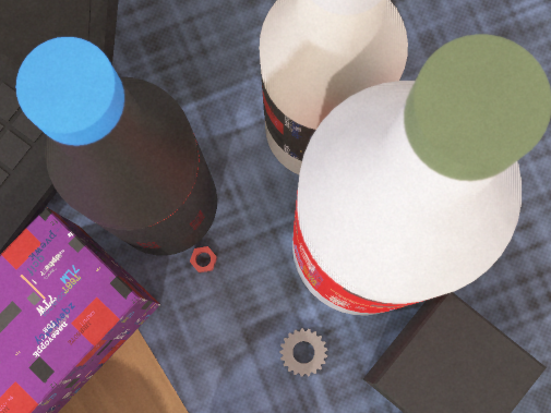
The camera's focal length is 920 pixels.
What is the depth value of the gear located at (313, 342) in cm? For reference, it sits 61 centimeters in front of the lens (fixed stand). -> 61 centimeters.
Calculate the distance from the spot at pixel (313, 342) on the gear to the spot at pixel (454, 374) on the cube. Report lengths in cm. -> 10.4 centimeters.
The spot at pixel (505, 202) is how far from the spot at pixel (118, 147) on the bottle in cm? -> 16.1 centimeters.
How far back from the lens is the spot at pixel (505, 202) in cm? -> 36.6 centimeters.
